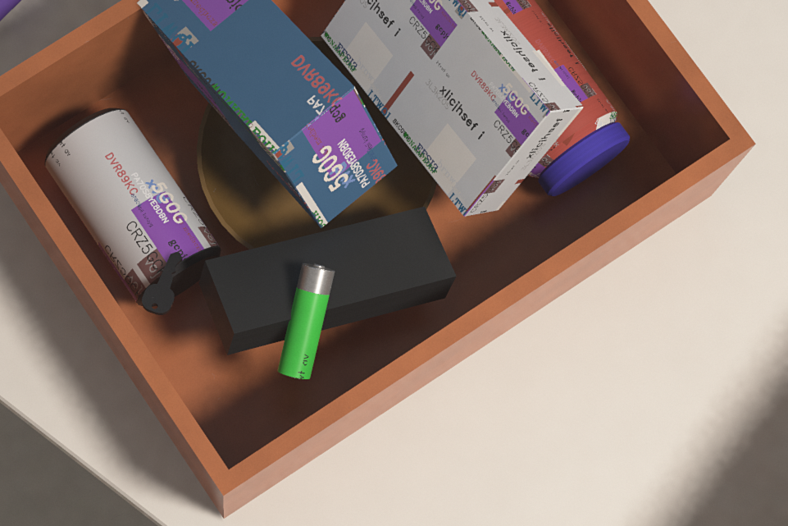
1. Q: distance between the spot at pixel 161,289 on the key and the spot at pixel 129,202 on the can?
roughly 0.06 meters
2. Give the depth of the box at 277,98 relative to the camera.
roughly 1.21 meters
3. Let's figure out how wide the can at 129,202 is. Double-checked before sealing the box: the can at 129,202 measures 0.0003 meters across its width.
It looks closer to 0.06 meters, so I'd double-check that 0.0003 meters.
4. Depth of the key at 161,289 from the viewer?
roughly 1.29 meters
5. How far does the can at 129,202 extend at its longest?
roughly 0.13 meters
